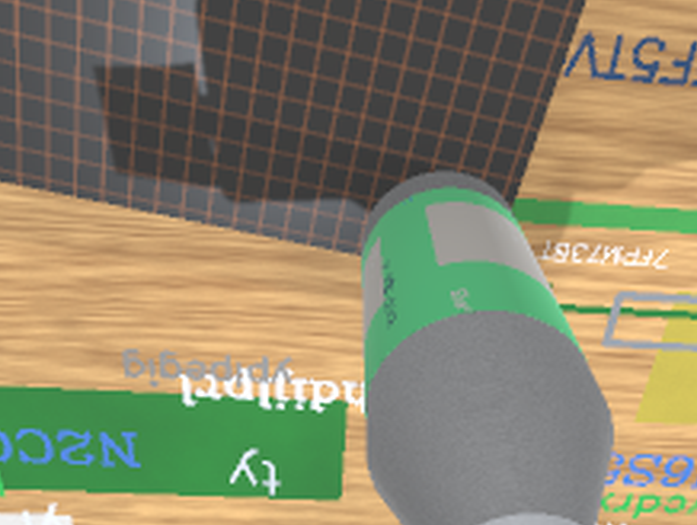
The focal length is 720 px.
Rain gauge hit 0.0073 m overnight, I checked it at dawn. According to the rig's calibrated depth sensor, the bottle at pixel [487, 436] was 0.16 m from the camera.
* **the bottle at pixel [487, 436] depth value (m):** 0.16
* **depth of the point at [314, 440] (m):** 0.36
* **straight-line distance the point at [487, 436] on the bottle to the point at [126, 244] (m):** 0.2
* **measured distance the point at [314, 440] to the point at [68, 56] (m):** 0.2
